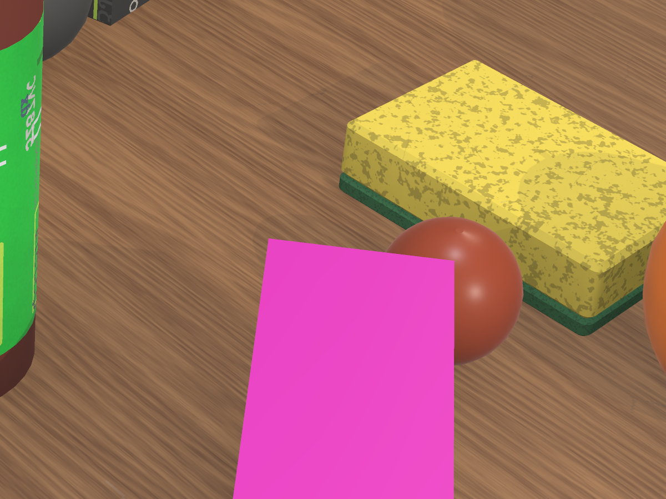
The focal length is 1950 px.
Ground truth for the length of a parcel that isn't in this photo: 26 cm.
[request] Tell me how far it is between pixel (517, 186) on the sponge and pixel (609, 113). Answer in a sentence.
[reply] I get 10.6 cm.
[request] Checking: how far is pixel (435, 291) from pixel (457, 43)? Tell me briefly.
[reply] About 25.2 cm, straight-line.
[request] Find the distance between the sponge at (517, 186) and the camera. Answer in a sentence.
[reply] I'd estimate 59.7 cm.
